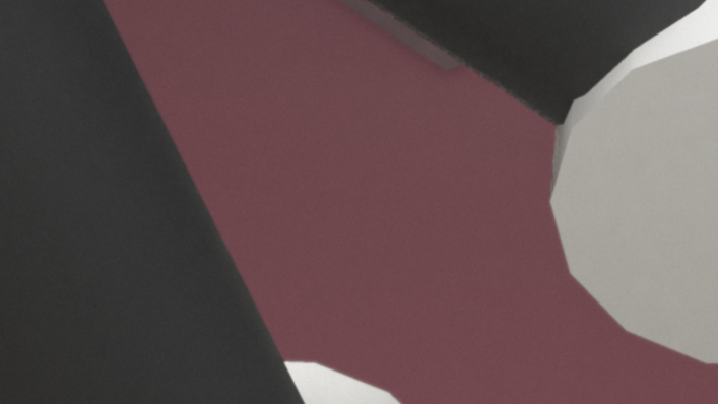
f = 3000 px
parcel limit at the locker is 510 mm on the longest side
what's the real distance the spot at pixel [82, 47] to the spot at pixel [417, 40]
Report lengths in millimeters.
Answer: 1869 mm.
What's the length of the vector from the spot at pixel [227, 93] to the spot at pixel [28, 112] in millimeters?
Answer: 1847 mm.
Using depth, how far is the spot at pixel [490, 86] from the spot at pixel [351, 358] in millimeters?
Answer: 349 mm.
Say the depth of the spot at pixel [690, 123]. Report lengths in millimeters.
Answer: 560 mm.
